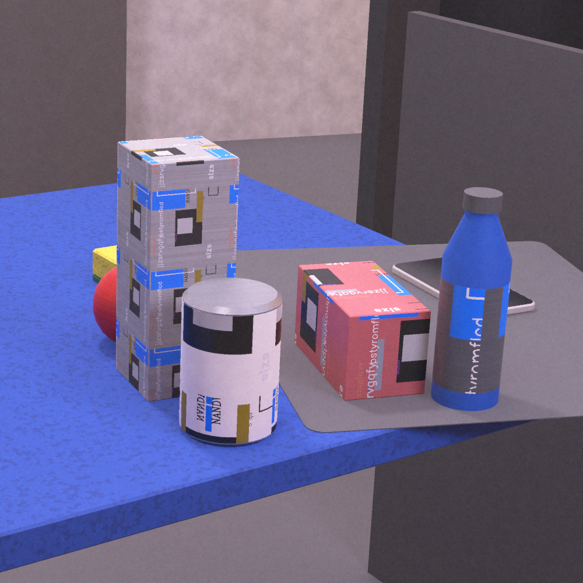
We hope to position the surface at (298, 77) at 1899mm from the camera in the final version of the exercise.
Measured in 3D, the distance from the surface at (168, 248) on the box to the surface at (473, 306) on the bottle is 239mm.
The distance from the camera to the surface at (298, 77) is 4805mm.
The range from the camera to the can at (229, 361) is 1067mm.
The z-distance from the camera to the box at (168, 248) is 1129mm.
